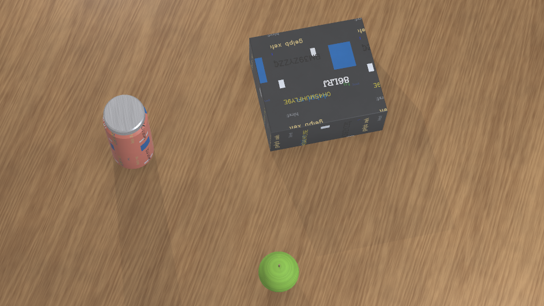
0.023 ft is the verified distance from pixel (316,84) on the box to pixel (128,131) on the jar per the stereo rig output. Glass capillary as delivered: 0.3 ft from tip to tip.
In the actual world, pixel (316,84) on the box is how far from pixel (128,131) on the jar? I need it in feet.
0.023 ft can't be right. It looks like about 1.1 ft.
